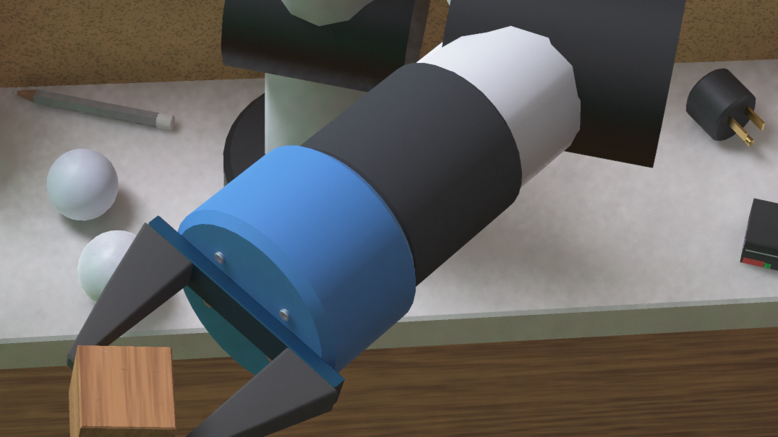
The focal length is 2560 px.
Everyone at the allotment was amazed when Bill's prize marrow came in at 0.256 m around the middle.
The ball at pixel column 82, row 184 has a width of 0.039 m.
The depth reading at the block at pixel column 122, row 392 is 0.924 m.
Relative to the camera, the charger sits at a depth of 1.434 m.
